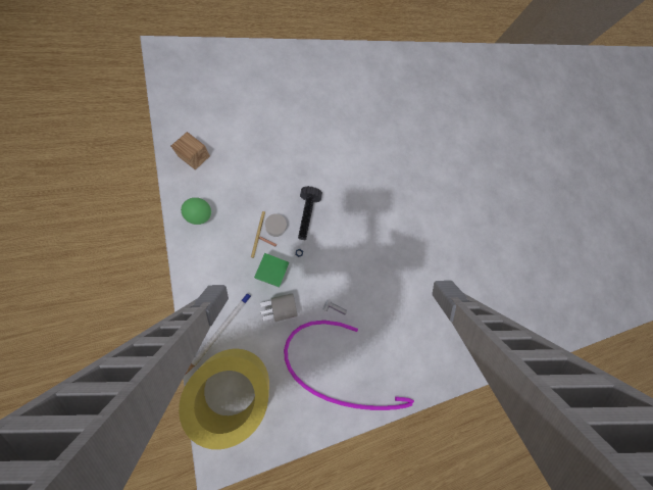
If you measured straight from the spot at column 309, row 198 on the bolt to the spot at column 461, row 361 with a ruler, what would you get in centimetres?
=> 41 cm.
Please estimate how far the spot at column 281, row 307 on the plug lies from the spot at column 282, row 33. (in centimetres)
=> 156.9 cm.
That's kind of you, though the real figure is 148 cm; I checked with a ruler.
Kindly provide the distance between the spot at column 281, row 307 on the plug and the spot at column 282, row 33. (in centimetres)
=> 148 cm.
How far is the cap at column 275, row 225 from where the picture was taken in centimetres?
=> 38.6 cm.
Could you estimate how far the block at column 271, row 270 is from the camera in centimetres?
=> 35.3 cm.
